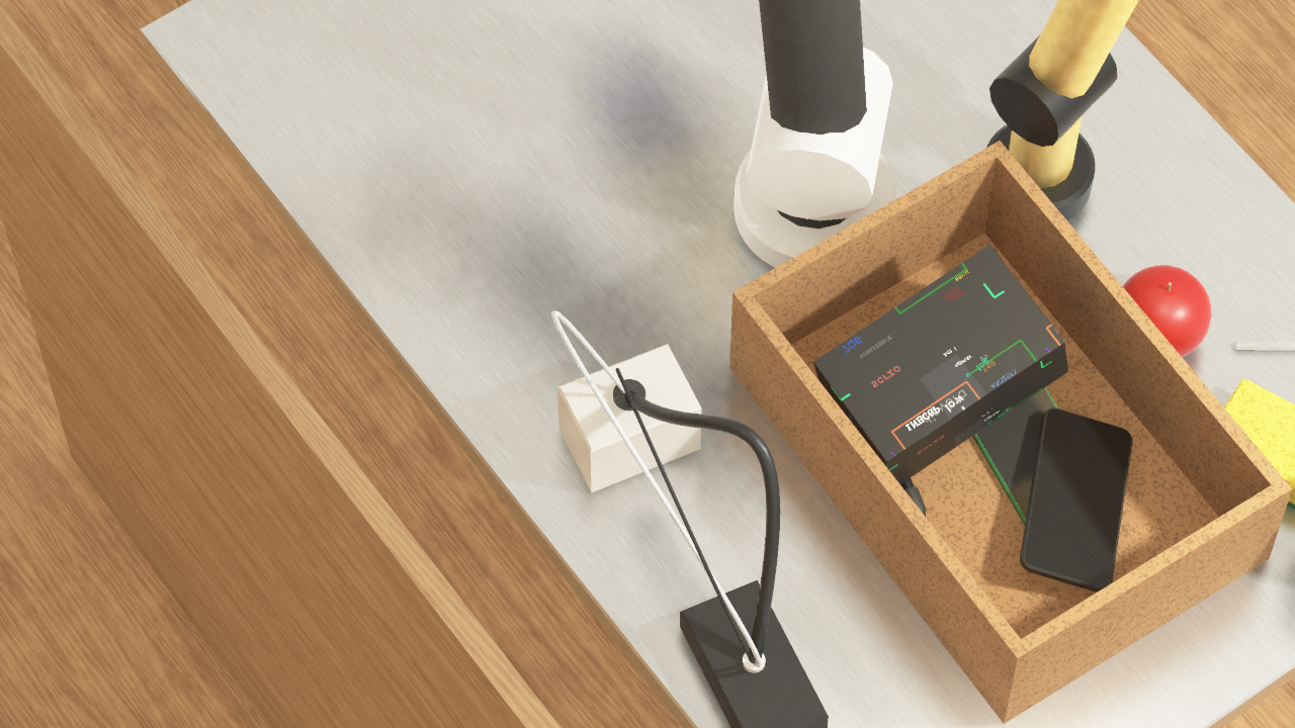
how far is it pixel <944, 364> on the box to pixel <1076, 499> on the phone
The segment joining pixel <944, 364> on the box and pixel <1076, 499> on the phone has a length of 15 cm.
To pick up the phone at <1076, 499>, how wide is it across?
Edge to edge, the phone at <1076, 499> spans 8 cm.
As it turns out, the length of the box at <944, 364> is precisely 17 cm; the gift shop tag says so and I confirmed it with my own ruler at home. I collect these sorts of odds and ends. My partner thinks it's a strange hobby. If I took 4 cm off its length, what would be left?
It works out to 13 cm.
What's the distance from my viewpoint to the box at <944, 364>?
The box at <944, 364> has a depth from the camera of 281 cm.
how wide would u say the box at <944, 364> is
Measured across, the box at <944, 364> comes to 12 cm.
